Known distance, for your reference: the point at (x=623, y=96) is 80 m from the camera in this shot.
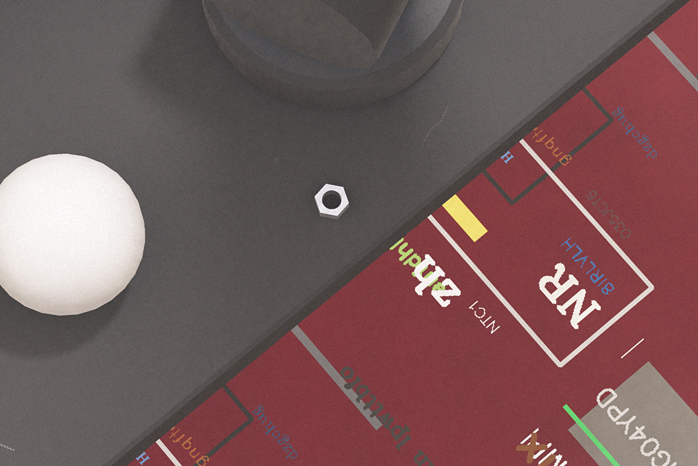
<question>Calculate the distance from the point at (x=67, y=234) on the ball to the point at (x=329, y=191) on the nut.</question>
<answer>4.9 inches</answer>
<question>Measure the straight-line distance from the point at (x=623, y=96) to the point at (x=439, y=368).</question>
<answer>10.5 inches</answer>
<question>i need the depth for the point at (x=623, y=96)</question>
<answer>That 80 m doesn't fit this picture. I'd estimate 80.4 inches.</answer>
